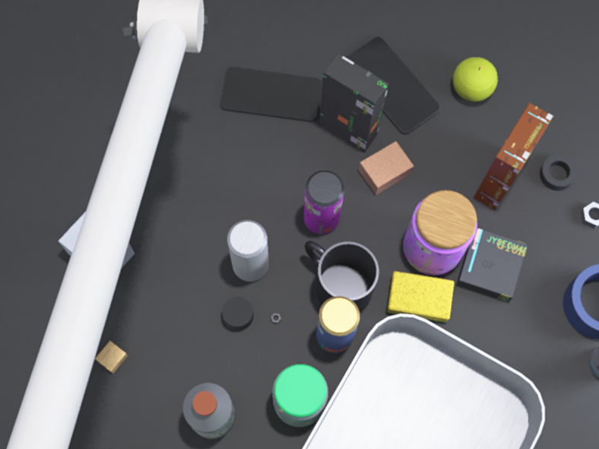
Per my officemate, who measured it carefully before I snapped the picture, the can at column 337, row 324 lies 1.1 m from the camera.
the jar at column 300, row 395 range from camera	1.1 m.
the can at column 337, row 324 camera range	1.1 m.
